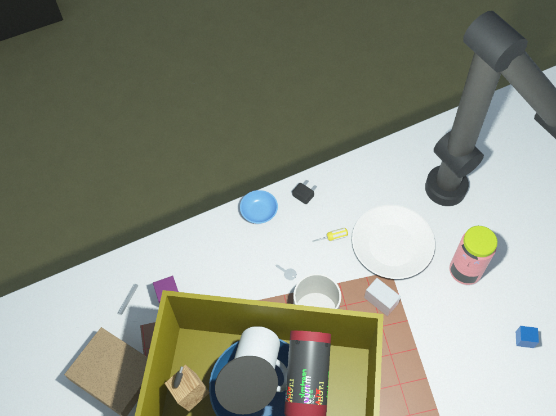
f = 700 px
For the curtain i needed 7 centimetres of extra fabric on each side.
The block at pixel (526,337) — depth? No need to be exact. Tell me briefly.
129 centimetres.
